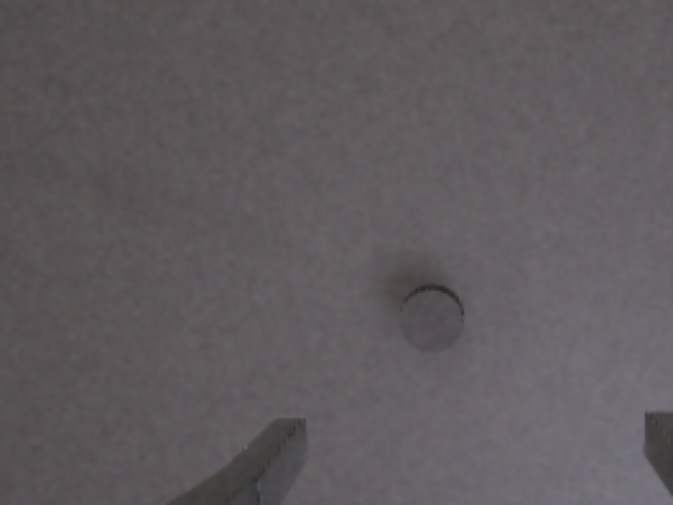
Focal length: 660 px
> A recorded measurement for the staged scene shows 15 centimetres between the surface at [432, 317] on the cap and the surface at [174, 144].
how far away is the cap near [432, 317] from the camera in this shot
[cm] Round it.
31 centimetres.
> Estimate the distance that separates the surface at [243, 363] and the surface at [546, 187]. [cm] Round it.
18 centimetres
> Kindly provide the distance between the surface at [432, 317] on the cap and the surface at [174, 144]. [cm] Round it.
It comes to 15 centimetres.
